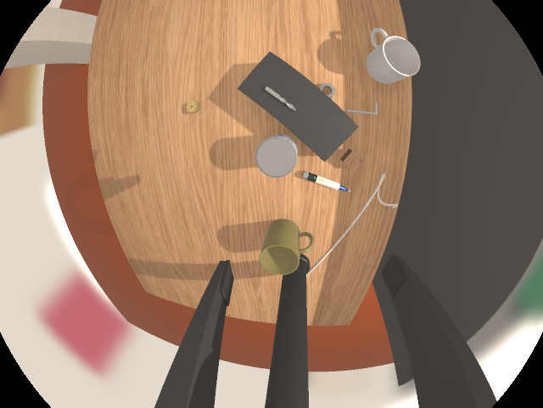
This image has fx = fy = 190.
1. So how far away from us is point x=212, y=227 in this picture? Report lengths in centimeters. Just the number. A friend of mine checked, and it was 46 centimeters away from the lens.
46
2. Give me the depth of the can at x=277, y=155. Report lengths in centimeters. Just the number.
27
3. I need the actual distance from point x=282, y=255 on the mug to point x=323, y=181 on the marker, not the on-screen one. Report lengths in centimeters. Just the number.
19
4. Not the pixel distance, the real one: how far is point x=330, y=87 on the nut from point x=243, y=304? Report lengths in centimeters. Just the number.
67.2
